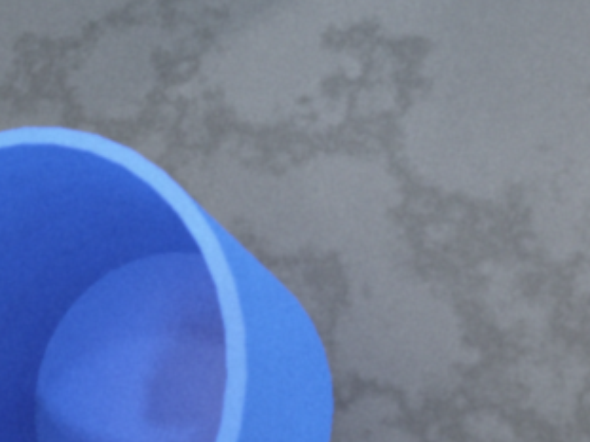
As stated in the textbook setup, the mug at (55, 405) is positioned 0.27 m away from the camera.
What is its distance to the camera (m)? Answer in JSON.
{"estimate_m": 0.27}
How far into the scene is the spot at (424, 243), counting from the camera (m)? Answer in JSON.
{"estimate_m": 0.266}
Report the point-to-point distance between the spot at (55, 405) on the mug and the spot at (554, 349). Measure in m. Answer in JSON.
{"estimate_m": 0.177}
